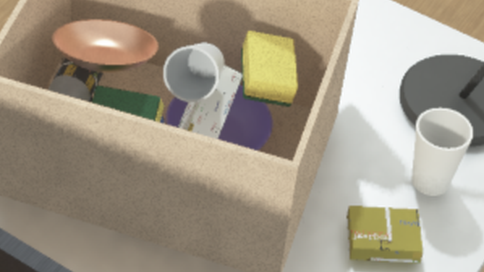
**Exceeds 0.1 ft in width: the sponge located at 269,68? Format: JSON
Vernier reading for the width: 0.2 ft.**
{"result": true}

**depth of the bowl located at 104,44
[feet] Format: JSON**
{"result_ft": 5.6}

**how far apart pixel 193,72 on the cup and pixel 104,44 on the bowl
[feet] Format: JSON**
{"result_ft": 0.4}

